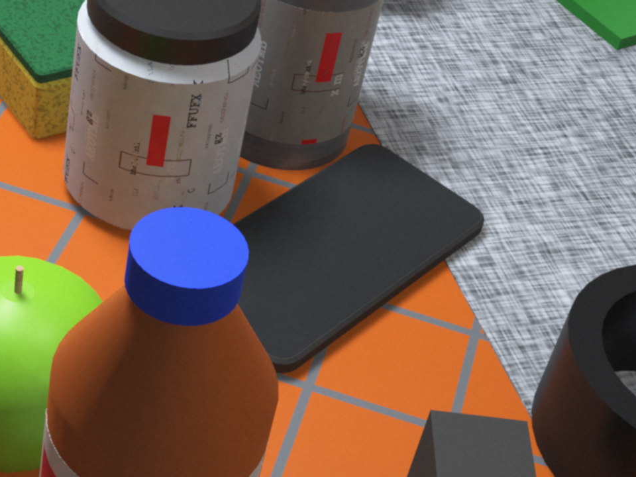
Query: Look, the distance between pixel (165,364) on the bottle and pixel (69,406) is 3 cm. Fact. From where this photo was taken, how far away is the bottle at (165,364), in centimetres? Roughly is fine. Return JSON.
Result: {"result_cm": 36}
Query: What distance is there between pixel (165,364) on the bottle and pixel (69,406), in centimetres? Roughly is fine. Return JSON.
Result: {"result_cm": 3}
